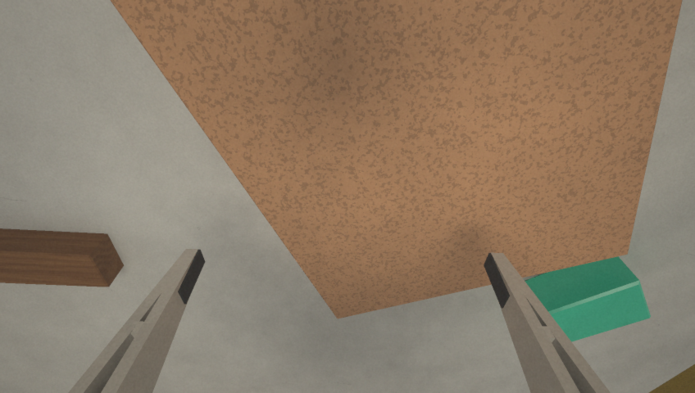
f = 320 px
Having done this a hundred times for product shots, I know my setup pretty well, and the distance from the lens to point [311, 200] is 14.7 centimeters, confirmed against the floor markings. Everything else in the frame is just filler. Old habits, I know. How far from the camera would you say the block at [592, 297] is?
20 centimeters
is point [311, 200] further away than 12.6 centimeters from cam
yes
